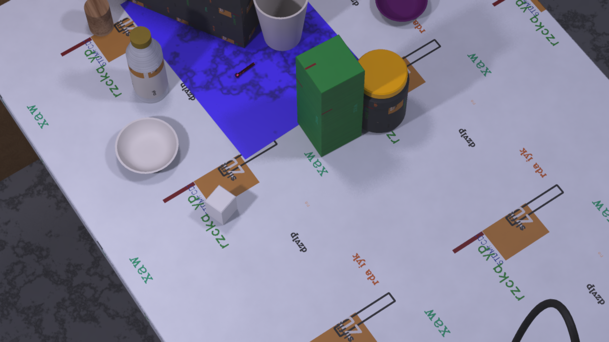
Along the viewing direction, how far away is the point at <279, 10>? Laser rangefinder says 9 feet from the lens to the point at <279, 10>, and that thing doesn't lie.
9 feet
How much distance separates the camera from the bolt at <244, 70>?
8.9 feet
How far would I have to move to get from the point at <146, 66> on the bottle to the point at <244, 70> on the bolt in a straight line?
0.7 feet
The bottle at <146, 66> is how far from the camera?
8.4 feet
